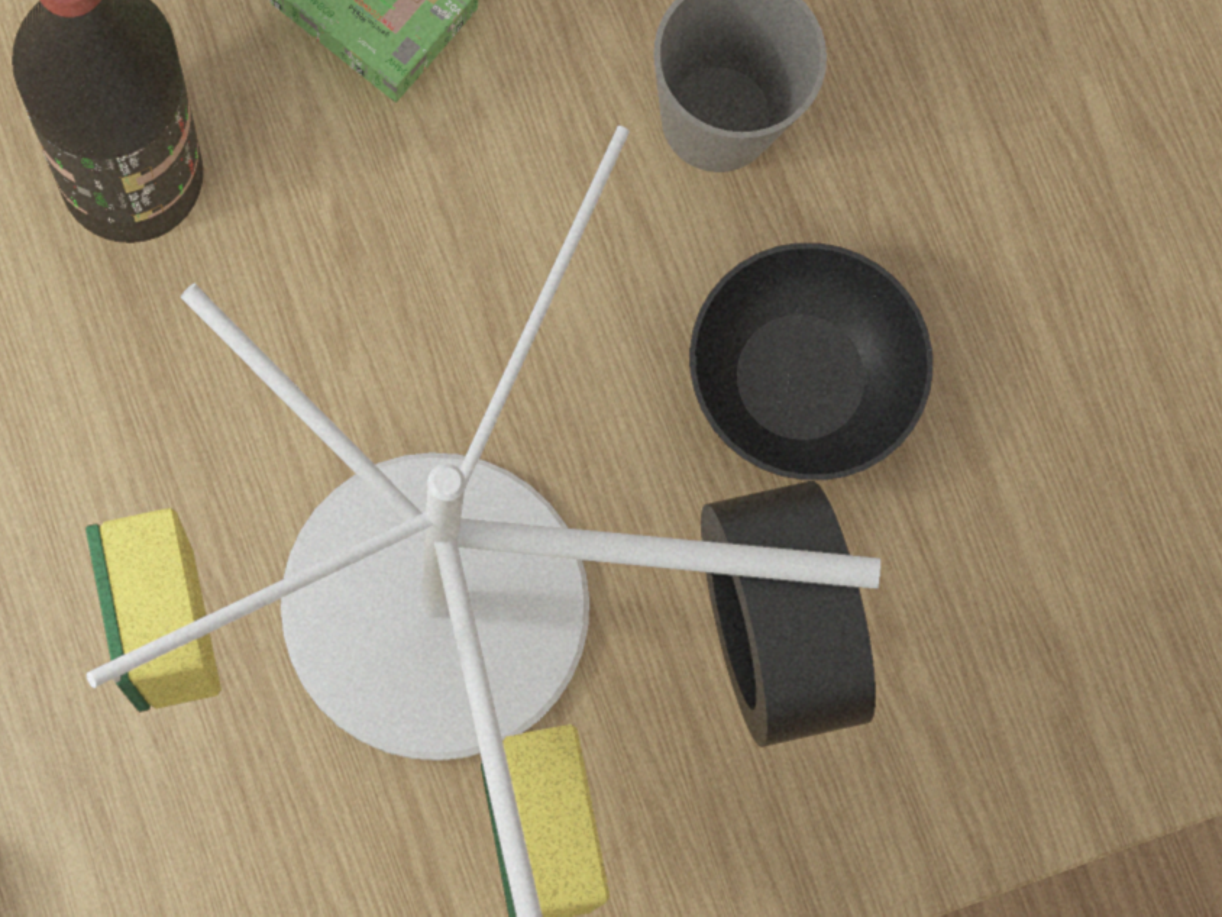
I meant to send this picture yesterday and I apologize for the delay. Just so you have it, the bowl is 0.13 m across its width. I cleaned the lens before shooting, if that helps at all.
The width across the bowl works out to 0.13 m.
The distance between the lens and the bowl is 1.58 m.
